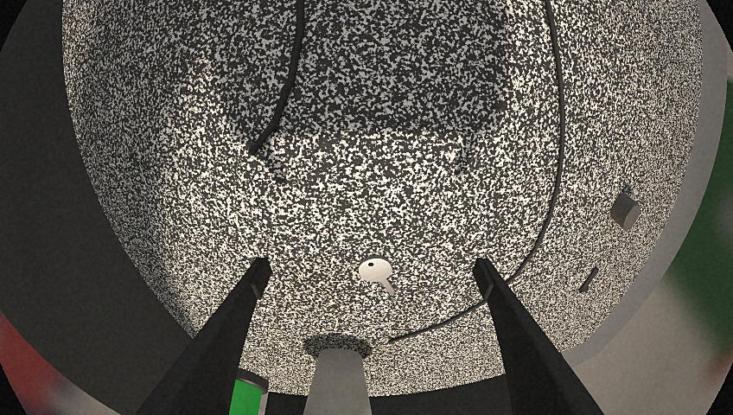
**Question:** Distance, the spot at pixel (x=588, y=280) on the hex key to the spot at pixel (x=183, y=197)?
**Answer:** ~42.2 centimeters

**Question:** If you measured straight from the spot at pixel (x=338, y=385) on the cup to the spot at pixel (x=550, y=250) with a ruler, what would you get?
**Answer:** Around 24.1 centimeters.

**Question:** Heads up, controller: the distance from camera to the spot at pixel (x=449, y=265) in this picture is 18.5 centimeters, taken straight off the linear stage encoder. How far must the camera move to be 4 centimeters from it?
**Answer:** That comes to 14.5 centimeters.

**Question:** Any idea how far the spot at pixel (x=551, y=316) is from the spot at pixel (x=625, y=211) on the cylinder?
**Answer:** Straight line: 18.4 centimeters.

